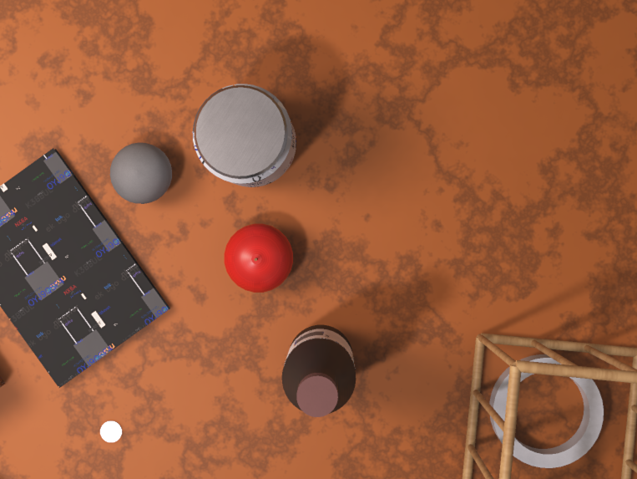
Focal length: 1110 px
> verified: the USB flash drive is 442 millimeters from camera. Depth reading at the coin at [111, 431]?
1035 millimeters
